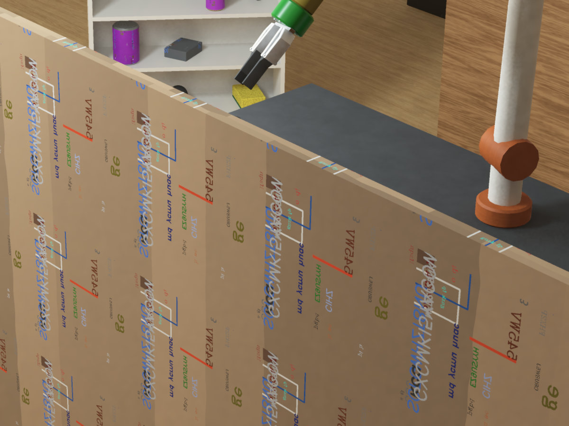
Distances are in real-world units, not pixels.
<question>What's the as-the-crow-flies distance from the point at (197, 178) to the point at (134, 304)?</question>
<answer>26 cm</answer>
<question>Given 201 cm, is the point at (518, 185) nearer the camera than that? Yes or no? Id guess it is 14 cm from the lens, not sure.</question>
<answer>No</answer>
